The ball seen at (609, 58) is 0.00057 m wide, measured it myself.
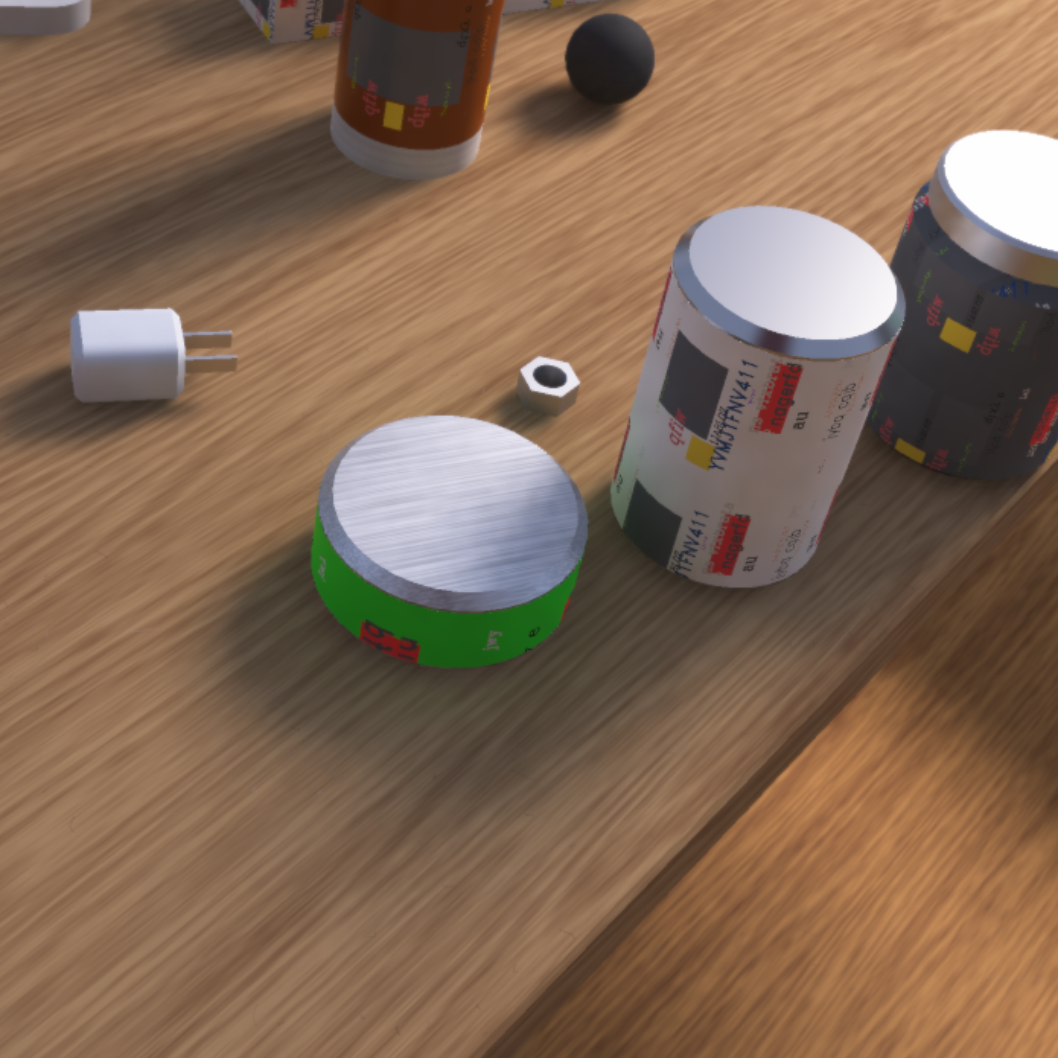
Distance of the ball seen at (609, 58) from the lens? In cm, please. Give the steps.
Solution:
0.00057 m can't be right, so I'll go by the picture.
True size ≈ 3.8 cm
Edges: (565, 59), (653, 59)
Size in pixels = 653 - 565 = 88 px
Focal length ≈ 1850 px
Distance from the camera = focal length · true size / size in pixels = 1850 · 3.8 / 88 = 79.9 cm
